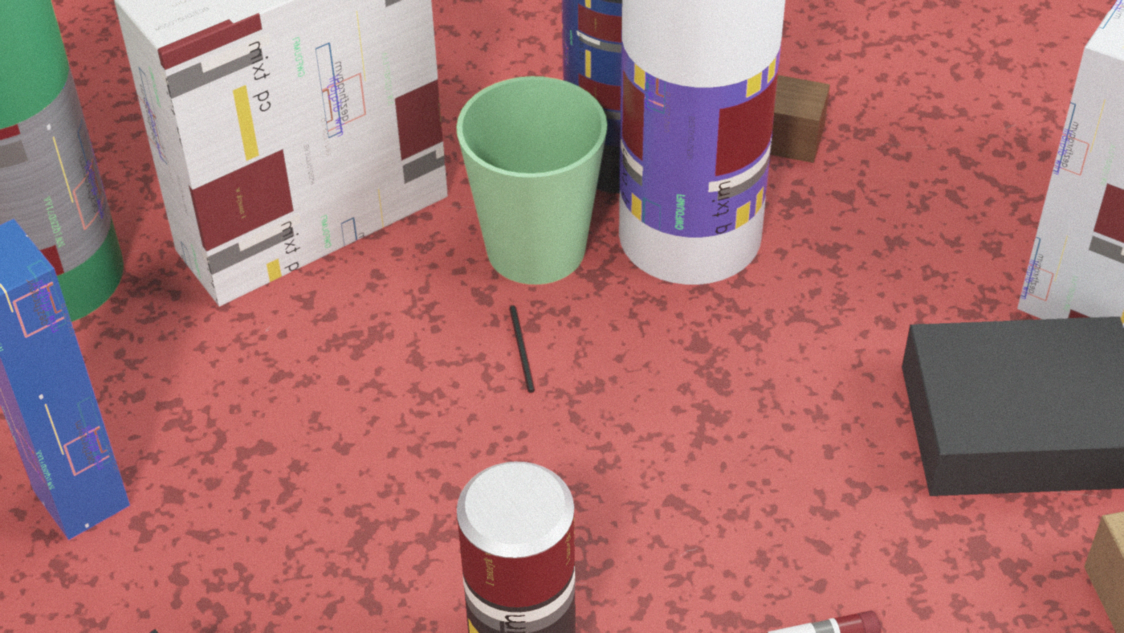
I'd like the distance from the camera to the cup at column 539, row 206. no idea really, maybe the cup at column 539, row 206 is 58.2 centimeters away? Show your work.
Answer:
Real size ≈ 7.6 cm
Opposite edges: (465, 167), (595, 191)
Size in the image = √((595 − 465)² + (191 − 167)²) = 132 px
Focal length ≈ 1810 px
Depth = focal length × real size / size in the image = 1810 × 7.6 / 132 = 104.2 cm
